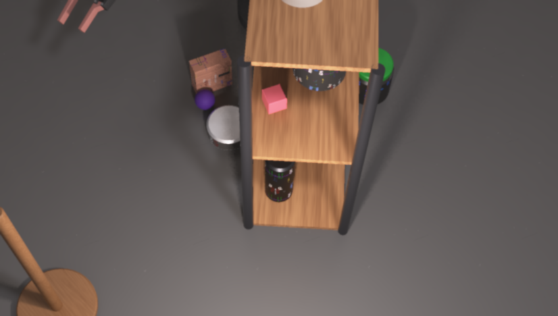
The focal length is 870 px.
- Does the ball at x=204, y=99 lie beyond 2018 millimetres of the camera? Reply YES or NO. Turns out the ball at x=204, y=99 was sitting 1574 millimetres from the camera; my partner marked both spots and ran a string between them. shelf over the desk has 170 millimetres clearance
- NO
